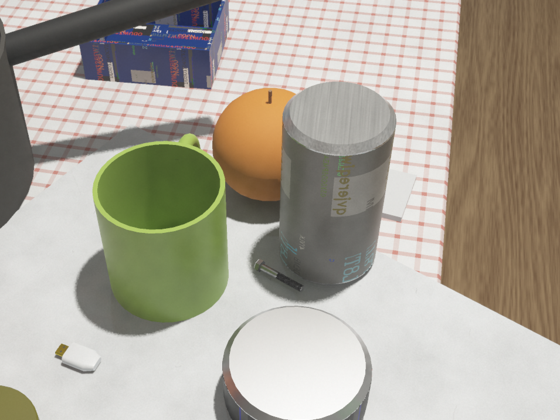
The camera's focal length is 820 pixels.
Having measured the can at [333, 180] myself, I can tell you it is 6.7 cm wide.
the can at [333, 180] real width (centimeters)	6.7
